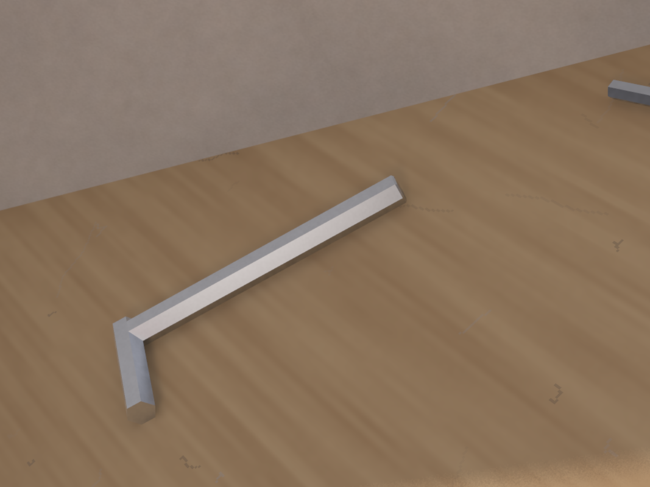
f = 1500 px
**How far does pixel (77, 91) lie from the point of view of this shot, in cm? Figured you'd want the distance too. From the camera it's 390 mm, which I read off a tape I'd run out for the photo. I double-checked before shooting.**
39 centimeters

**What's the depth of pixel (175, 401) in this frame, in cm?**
around 34.3 centimeters

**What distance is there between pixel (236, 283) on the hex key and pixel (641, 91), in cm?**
around 10.3 centimeters

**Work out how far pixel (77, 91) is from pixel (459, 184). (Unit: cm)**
around 10.8 centimeters

